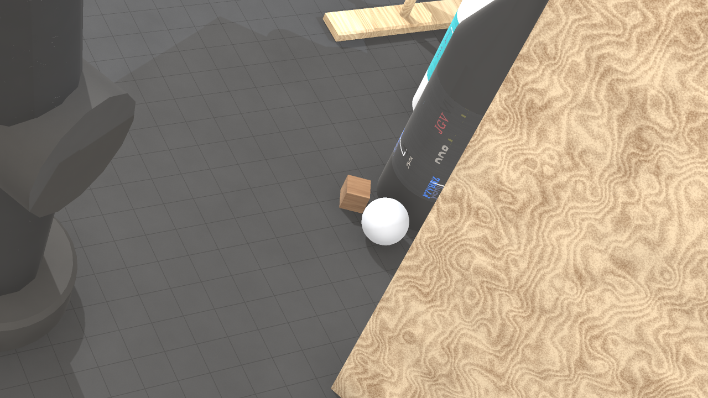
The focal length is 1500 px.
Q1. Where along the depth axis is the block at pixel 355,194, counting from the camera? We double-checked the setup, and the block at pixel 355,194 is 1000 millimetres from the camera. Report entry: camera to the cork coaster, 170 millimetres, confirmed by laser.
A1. 1000 millimetres

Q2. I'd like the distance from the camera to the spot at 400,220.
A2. 981 millimetres

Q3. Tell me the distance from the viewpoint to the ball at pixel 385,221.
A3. 978 millimetres

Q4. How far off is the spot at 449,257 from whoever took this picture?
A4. 796 millimetres

